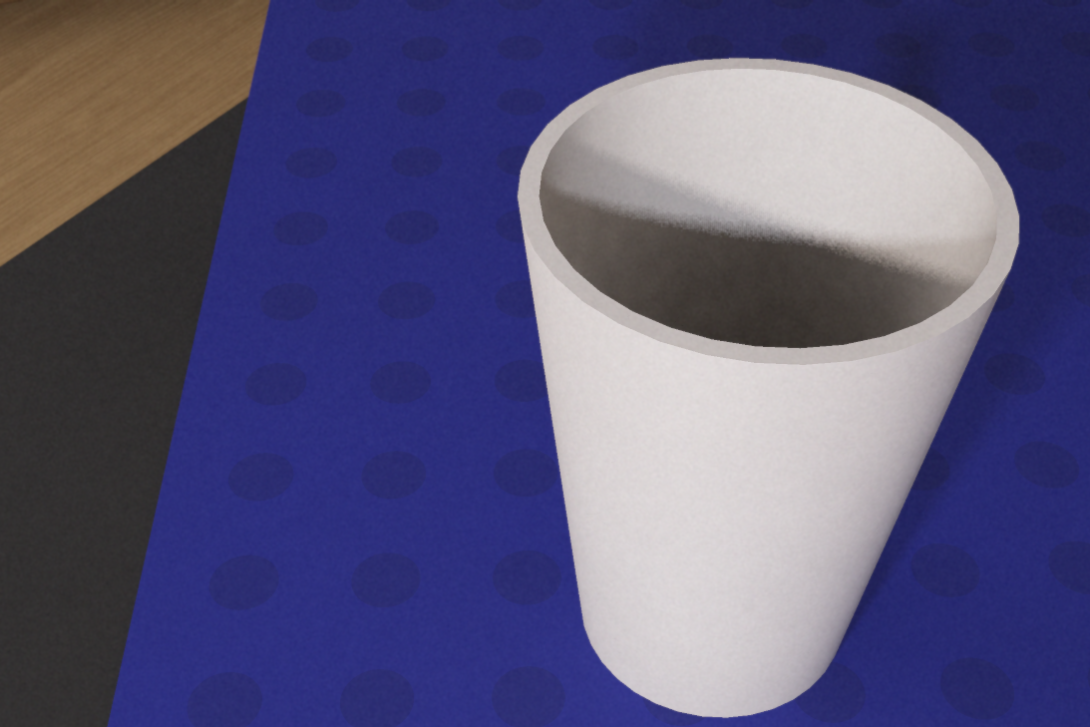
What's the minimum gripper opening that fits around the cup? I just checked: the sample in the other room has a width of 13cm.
6.3cm
